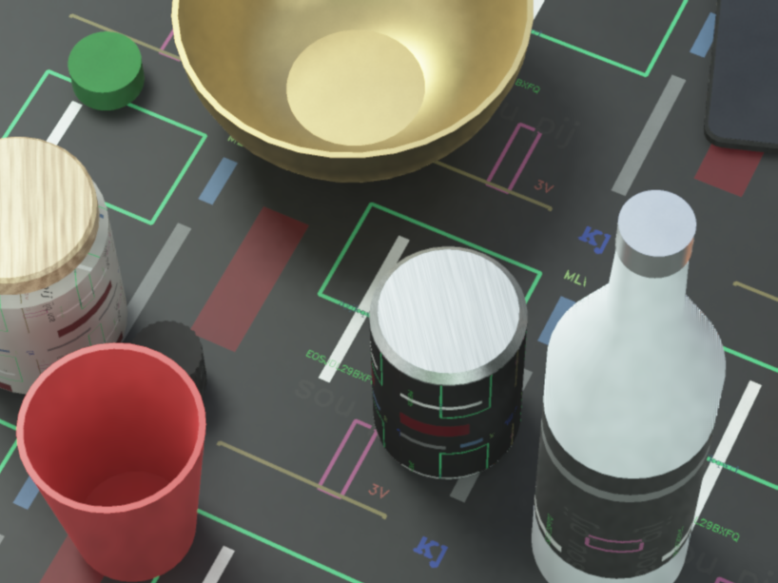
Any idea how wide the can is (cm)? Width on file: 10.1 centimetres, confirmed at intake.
10.1 centimetres.
